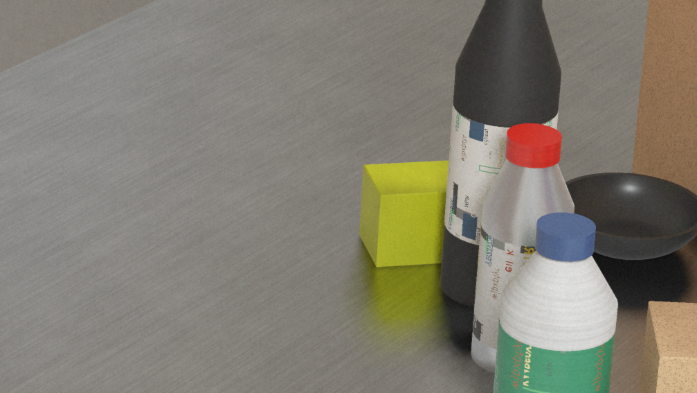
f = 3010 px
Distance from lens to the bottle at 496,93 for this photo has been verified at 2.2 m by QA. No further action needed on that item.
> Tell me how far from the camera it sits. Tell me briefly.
Depth: 2.2 m.
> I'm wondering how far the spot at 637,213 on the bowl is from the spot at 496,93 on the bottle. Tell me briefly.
Straight line: 0.27 m.
